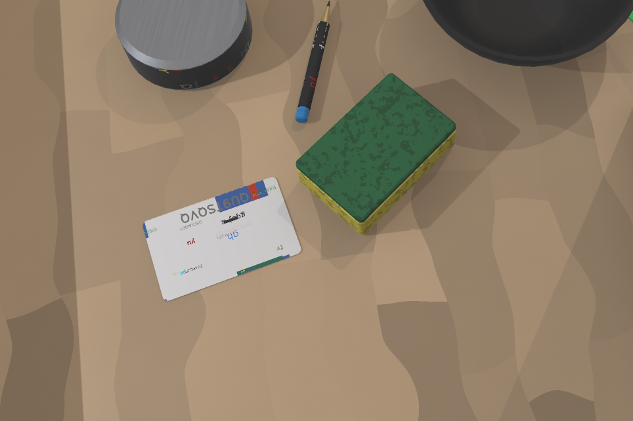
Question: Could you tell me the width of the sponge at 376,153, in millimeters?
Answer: 60mm

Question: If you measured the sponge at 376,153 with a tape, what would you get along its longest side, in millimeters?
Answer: 89mm.

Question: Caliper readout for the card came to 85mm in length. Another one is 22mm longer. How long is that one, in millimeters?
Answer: That comes to 107mm.

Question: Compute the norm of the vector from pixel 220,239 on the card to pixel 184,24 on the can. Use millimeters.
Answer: Straight line: 139mm.

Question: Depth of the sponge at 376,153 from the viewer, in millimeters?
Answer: It's 581mm away.

